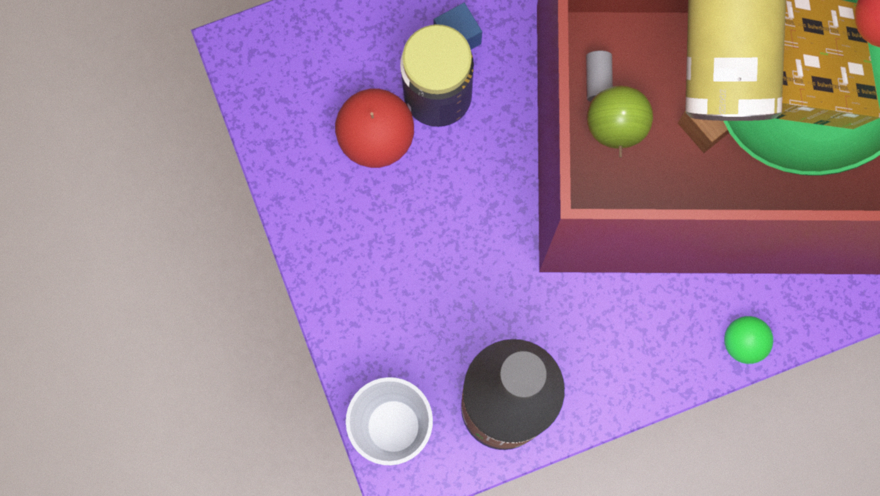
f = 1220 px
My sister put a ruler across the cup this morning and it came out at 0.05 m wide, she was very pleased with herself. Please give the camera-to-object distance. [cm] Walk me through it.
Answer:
Real span ≈ 5.0 cm (as stated)
Edges: (346, 421), (432, 421)
Apparent span = 432 - 346 = 86 px
Depth = focal length * real span / apparent span = 1220 * 5.0 / 86 = 70.9 cm
